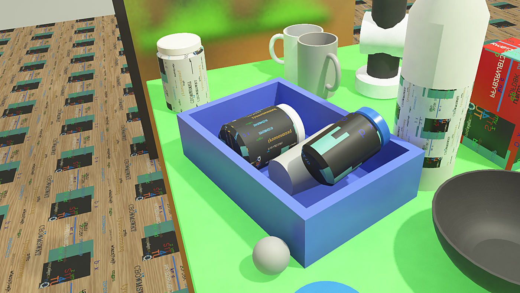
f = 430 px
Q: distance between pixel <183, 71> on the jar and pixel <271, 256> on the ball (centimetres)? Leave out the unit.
41.6
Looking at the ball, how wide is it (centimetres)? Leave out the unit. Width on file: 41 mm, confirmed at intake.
4.1
